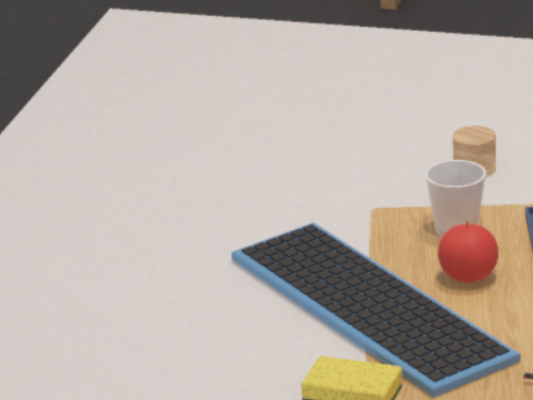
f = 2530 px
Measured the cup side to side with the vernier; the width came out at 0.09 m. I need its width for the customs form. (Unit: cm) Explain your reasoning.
Real size ≈ 9.0 cm, as given
Answer: 9.0 cm
